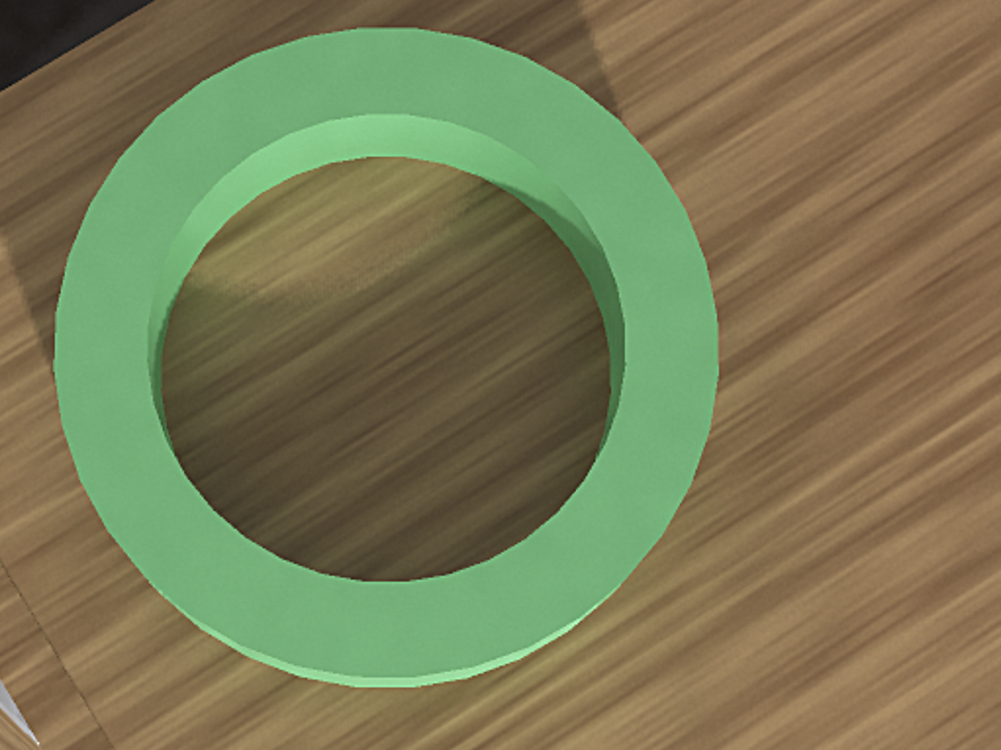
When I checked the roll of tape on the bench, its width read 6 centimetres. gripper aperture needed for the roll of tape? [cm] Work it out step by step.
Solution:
Actual size ≈ 6.0 cm, as given
So the width is 6.0 cm.
